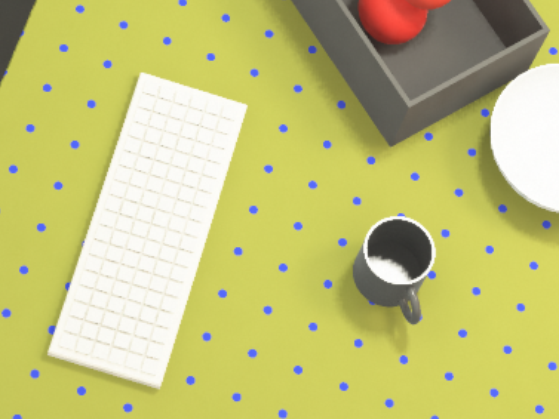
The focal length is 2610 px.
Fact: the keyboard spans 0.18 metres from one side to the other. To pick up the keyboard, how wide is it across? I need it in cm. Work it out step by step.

Physical size = 18.0 cm (from the question)
Answer: 18.0 cm
